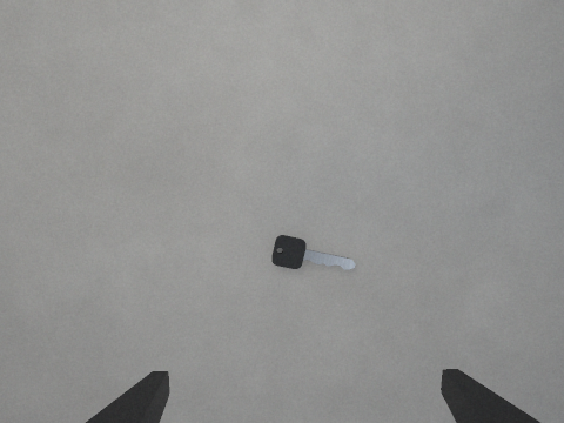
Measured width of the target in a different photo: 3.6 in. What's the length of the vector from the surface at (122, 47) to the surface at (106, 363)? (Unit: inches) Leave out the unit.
7.6

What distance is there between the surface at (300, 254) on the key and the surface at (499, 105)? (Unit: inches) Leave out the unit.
5.9

